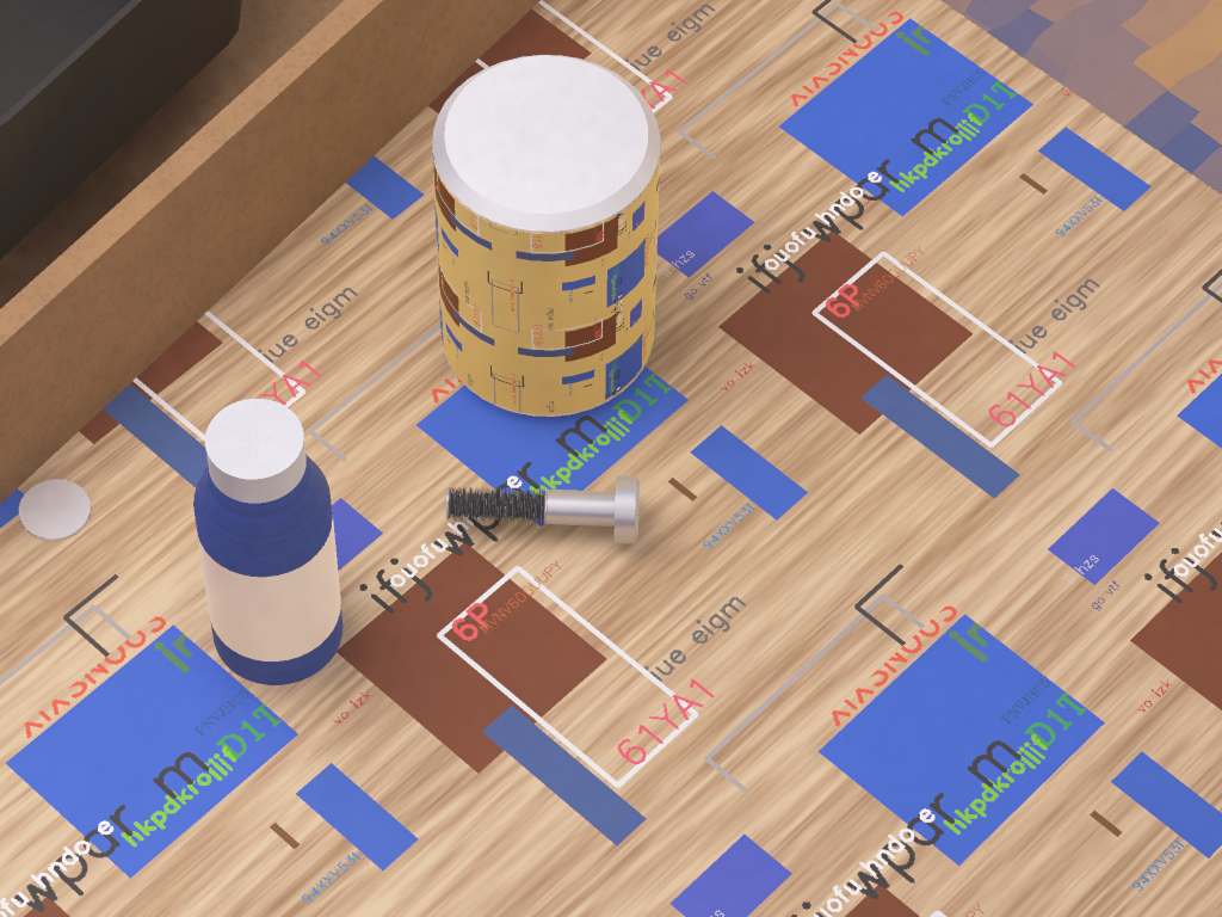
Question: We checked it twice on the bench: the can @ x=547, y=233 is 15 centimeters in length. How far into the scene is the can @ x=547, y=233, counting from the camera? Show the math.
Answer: Physical size = 15.0 cm (from the question)
Endpoints: (546, 55), (546, 416)
Size in pixels = 416 - 55 = 361 px
Focal length ≈ 3620 px
Depth = focal length · physical size / size in pixels = 3620 · 15.0 / 361 = 150.4 cm
